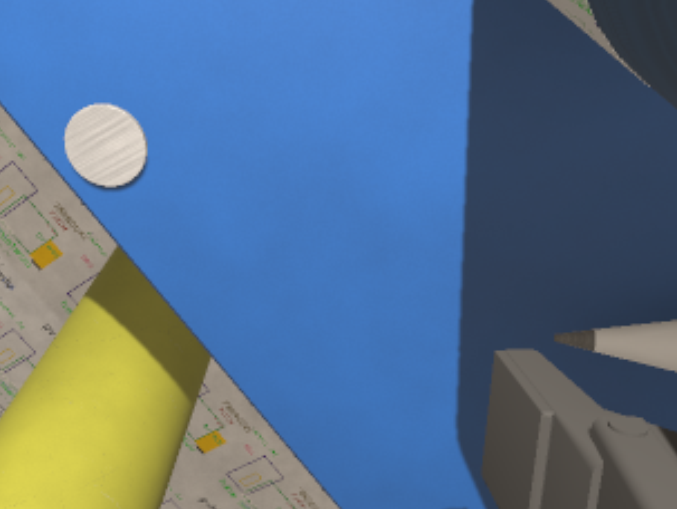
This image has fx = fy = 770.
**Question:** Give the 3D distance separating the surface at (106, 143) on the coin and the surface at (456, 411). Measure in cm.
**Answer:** ~13 centimetres

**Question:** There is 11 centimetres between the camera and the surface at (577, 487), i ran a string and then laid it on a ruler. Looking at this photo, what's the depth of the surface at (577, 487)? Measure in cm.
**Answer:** The depth is 11 centimetres.

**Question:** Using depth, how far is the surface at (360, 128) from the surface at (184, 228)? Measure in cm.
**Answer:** 6 centimetres

